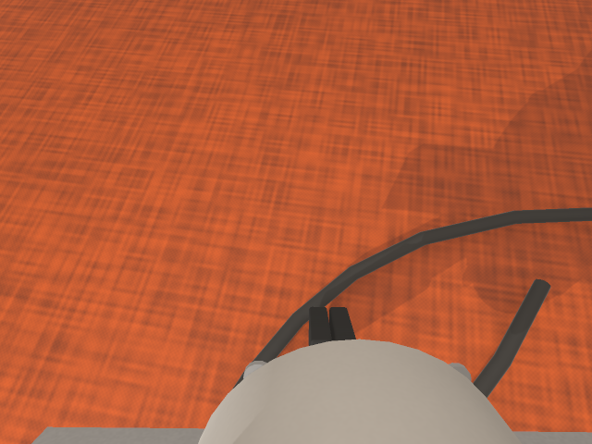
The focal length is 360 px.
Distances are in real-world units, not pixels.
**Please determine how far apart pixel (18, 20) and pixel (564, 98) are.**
About 323 millimeters, straight-line.

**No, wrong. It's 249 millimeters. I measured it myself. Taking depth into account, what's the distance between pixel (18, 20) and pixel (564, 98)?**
I get 249 millimeters.

